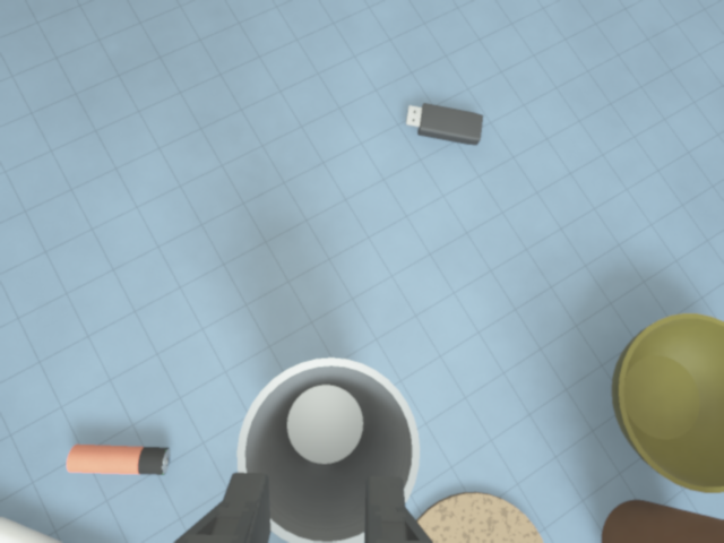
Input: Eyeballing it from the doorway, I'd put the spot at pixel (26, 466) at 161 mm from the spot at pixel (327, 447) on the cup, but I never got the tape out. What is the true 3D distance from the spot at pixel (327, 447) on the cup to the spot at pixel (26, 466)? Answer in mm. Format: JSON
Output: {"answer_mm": 167}
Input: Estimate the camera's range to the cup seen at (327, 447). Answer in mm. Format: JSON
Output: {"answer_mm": 280}
